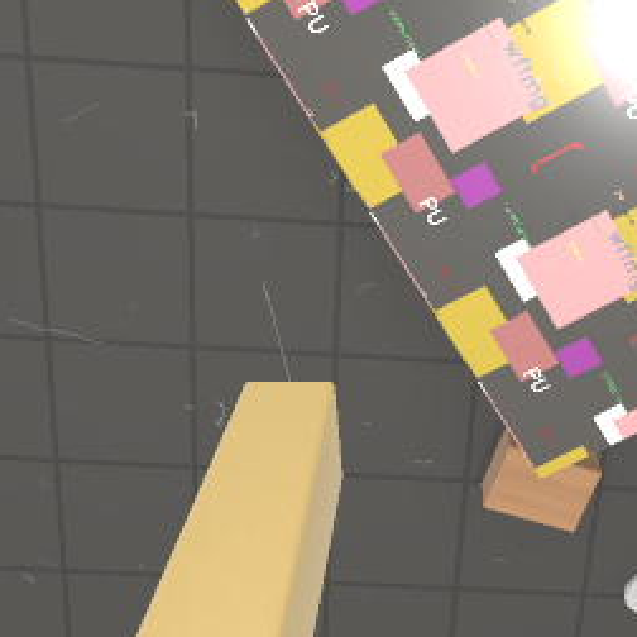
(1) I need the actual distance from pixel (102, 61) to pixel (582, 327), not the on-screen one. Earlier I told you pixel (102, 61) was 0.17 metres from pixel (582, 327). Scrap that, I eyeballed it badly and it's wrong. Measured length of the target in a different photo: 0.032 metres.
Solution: ~0.193 metres
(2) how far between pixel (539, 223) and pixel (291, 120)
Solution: ~0.103 metres
